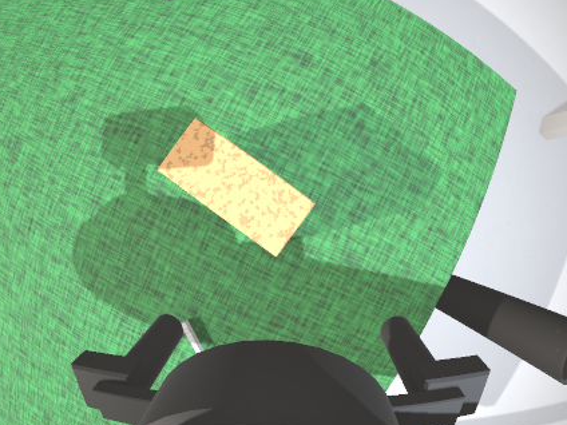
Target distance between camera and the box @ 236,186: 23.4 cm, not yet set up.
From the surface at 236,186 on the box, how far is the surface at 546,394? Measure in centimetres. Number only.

227.1

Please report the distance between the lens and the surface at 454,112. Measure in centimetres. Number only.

26.4

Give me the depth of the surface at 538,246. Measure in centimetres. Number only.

121.4

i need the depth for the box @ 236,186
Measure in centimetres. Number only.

18.4

